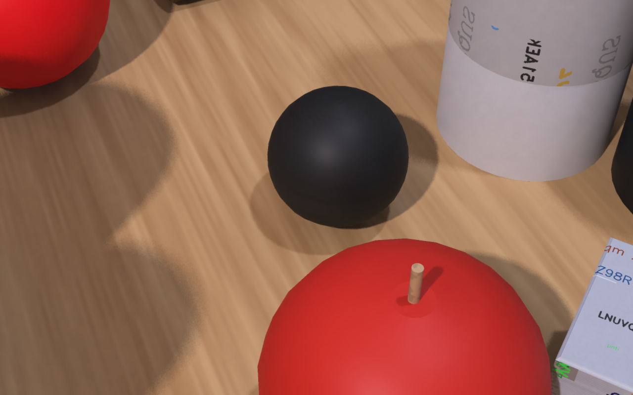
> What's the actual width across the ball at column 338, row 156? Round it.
Maybe 4 cm.
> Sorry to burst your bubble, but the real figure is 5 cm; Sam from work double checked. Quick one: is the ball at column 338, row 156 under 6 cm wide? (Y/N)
Y.
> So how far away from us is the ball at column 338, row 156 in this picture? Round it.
That's 32 cm.
